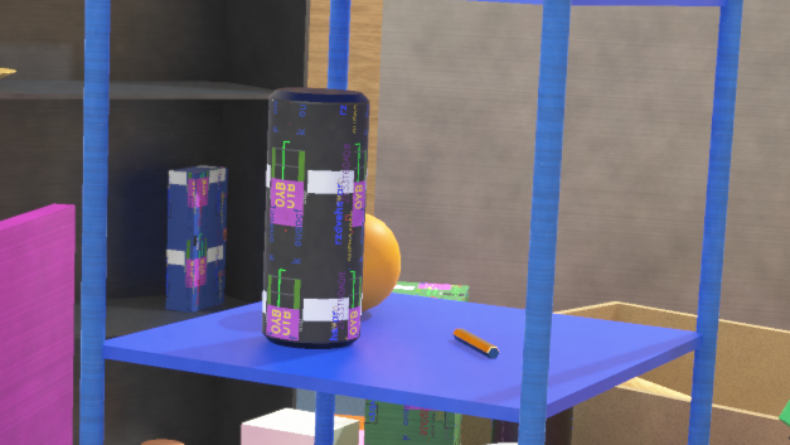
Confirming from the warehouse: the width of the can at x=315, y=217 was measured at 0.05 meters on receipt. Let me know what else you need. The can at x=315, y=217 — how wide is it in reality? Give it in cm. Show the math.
Physical size = 5.0 cm (from the question)
There's nothing to calculate: the width is 5.0 cm.
